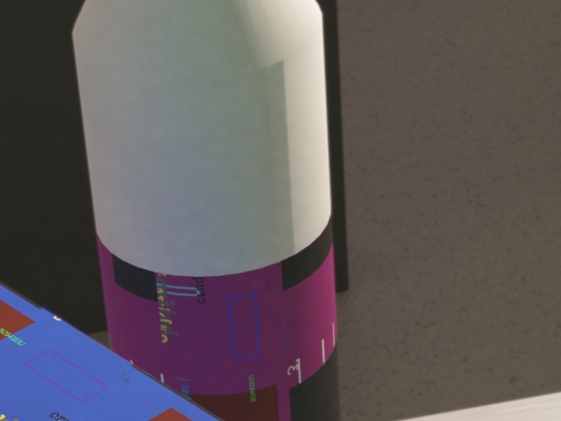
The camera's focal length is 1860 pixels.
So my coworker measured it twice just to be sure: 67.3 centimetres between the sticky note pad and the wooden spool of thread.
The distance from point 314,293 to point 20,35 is 122.6 centimetres.
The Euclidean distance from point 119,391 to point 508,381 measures 147.5 centimetres.
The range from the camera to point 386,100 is 249.7 centimetres.
